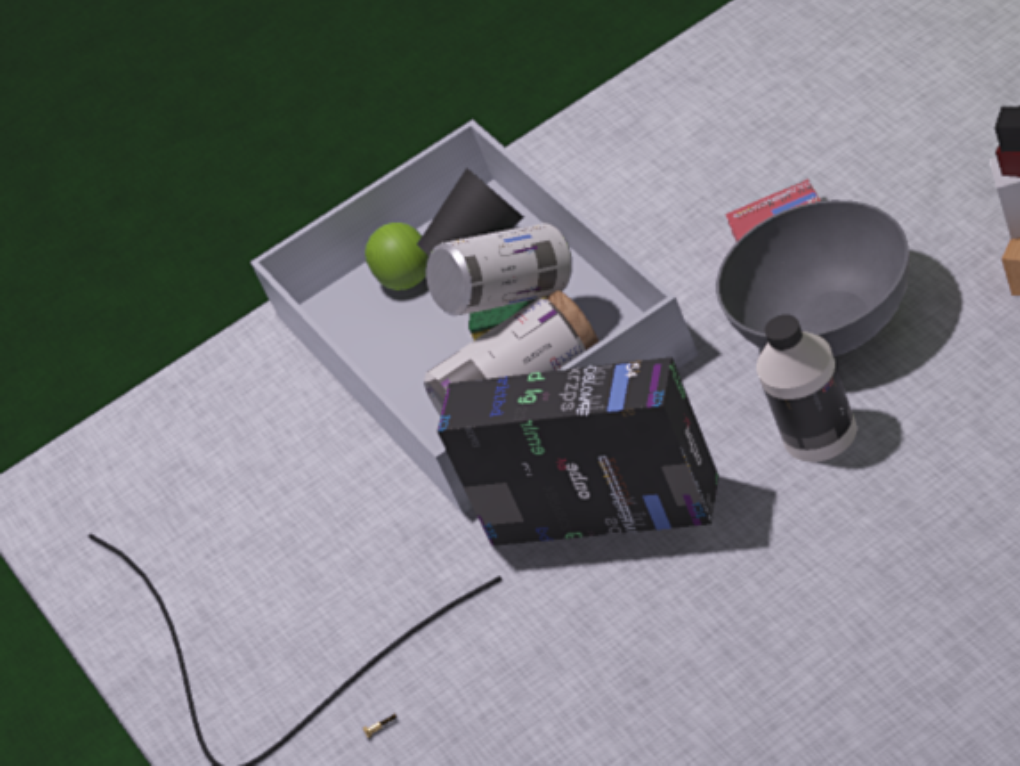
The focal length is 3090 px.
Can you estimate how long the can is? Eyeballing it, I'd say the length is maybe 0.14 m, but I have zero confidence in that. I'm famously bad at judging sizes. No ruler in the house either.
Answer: Around 0.13 m long.
